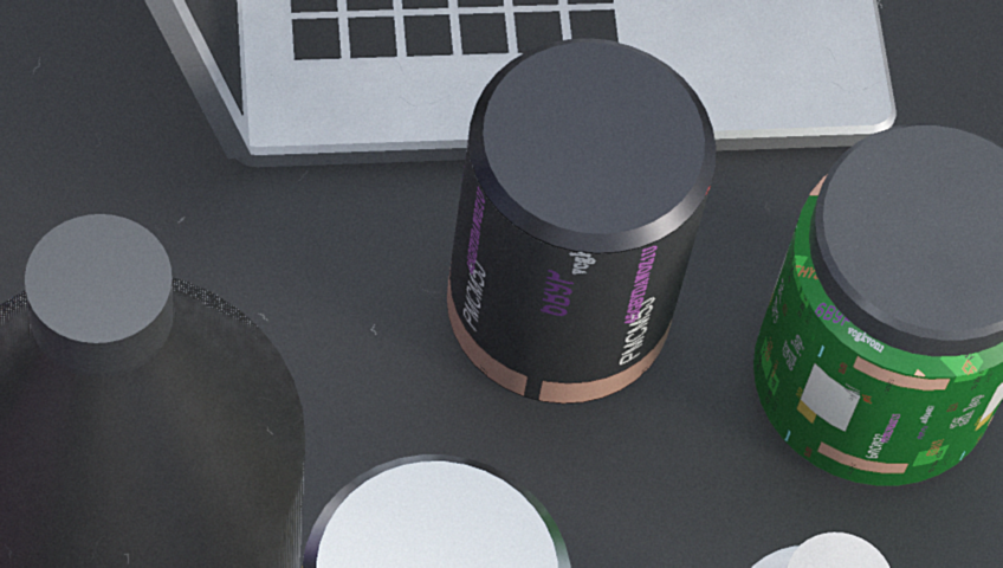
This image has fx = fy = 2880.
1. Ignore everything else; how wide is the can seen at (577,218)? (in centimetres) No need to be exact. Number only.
7
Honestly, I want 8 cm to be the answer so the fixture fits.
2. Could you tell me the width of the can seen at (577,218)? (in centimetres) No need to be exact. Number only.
7
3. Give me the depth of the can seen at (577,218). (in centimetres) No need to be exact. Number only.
84
